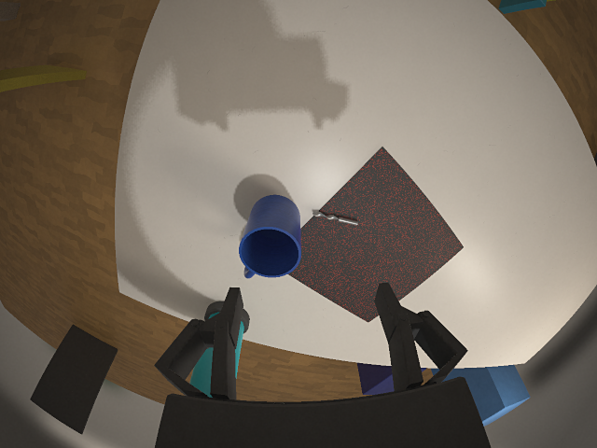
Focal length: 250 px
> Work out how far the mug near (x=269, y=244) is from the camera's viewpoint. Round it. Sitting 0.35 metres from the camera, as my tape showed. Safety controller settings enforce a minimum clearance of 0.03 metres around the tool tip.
0.35 metres
